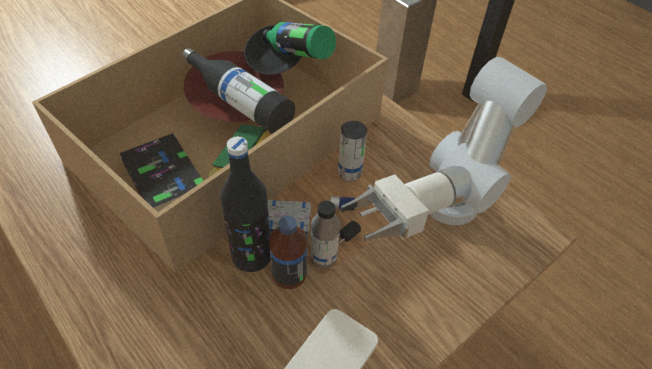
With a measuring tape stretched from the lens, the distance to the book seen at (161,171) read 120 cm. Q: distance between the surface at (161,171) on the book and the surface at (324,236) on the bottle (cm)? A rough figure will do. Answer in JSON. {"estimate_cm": 44}
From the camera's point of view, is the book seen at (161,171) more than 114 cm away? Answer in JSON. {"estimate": true}
